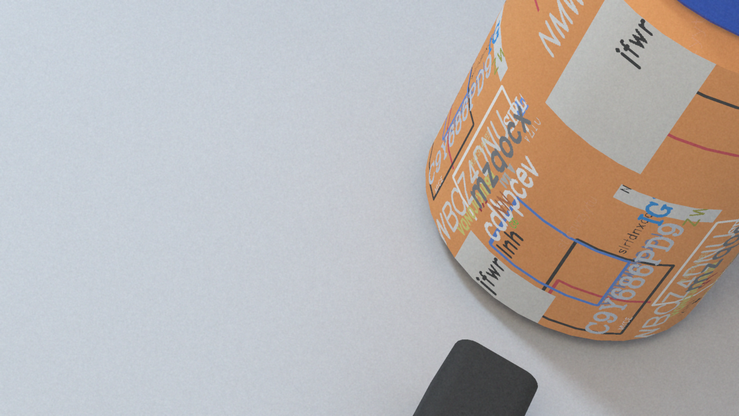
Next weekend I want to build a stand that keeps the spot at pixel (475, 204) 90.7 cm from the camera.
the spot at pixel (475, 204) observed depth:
39.2 cm
